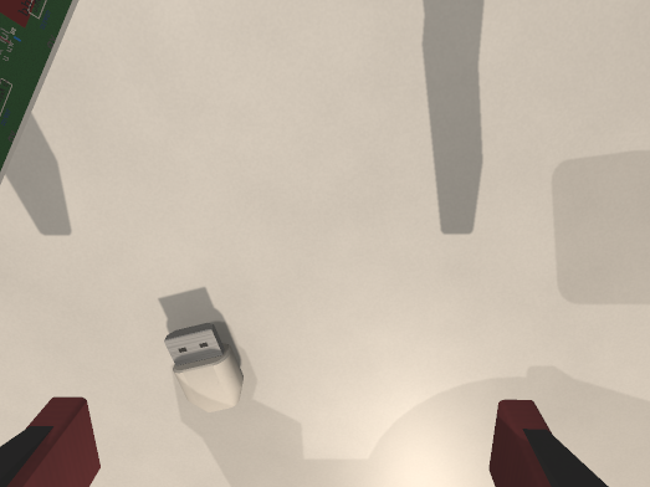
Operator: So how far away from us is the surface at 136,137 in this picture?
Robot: In camera coordinates, the surface at 136,137 has a depth of 12.5 cm.
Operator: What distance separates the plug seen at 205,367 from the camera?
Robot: The plug seen at 205,367 sits 13.8 cm from the camera.
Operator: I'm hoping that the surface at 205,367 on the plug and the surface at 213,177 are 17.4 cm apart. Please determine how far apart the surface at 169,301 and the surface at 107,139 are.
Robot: The direct distance between the surface at 169,301 and the surface at 107,139 works out to 4.6 cm.
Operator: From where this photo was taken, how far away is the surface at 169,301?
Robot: The camera sees the surface at 169,301 at a depth of 14.2 cm.
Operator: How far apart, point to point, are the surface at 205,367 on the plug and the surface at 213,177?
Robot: As the crow flies, the surface at 205,367 on the plug to the surface at 213,177 is 5.2 cm.
